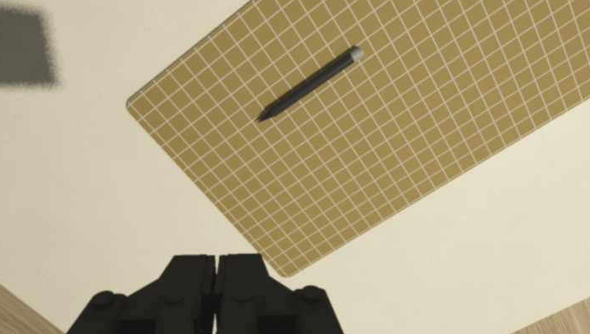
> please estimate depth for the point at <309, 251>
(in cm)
43.5 centimetres
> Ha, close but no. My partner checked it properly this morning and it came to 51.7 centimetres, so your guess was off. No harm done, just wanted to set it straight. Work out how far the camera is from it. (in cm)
51.7 centimetres
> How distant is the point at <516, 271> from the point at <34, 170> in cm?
66.5 centimetres
